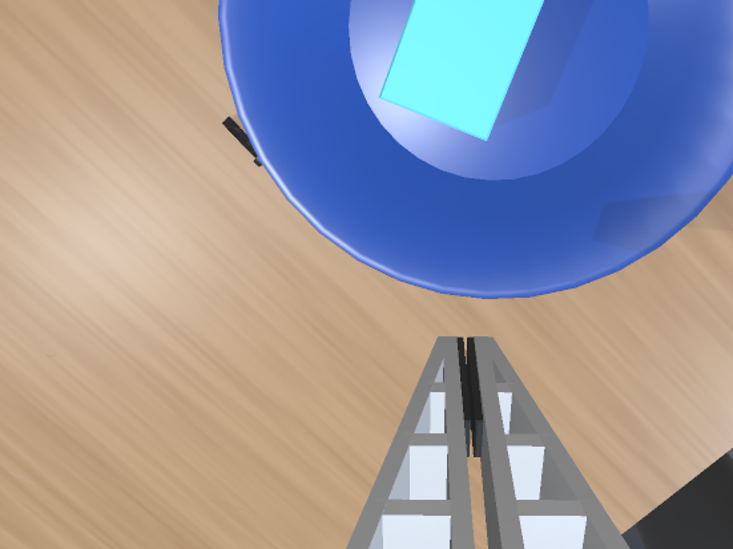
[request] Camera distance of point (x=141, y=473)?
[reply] 29.2 centimeters
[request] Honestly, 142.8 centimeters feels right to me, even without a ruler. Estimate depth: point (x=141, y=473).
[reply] 29.2 centimeters
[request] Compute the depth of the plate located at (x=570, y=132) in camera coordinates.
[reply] 23.3 centimeters
